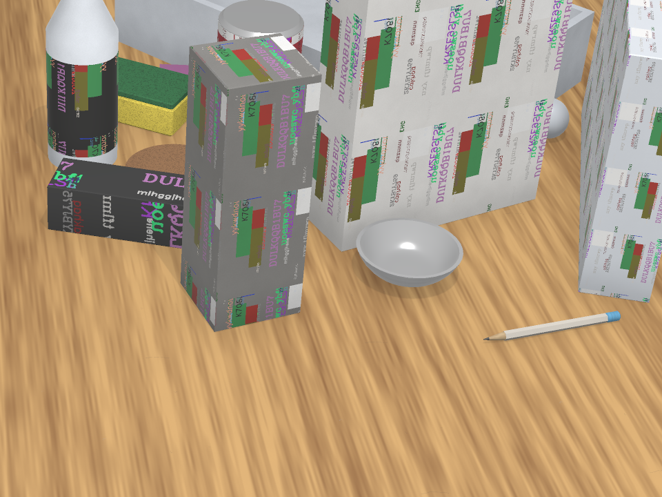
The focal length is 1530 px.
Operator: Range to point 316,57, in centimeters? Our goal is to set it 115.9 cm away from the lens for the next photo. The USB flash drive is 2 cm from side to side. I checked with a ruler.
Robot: 135.8 cm
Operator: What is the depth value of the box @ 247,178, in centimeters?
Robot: 106.1 cm
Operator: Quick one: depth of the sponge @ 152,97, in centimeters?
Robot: 134.3 cm
